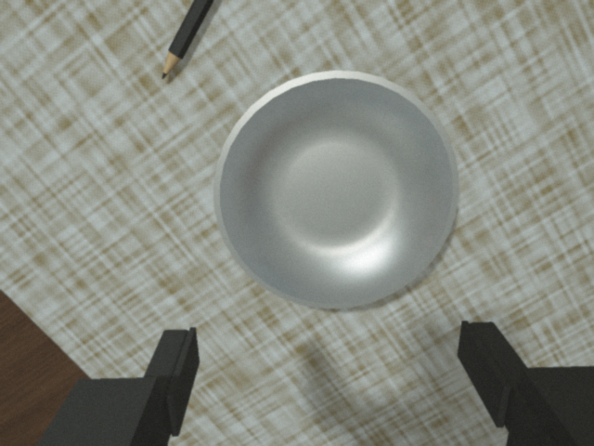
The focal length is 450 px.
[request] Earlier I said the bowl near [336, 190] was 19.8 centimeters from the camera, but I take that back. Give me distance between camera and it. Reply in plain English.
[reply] Roughly 23.2 centimeters.
